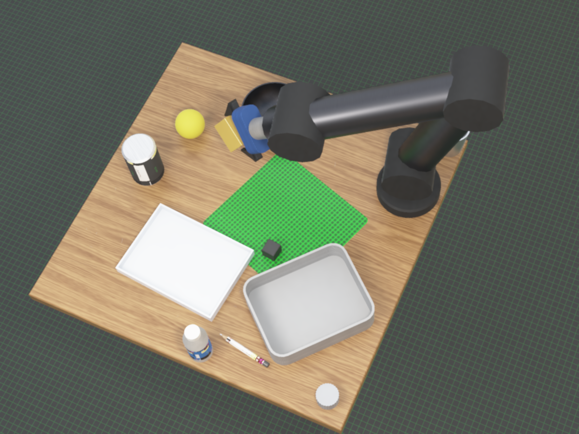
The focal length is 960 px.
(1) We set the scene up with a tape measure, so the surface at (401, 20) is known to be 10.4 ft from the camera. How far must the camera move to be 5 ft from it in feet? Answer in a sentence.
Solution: That would be 5.4 ft.
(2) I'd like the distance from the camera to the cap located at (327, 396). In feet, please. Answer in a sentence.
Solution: In camera coordinates, the cap located at (327, 396) has a depth of 5.7 ft.
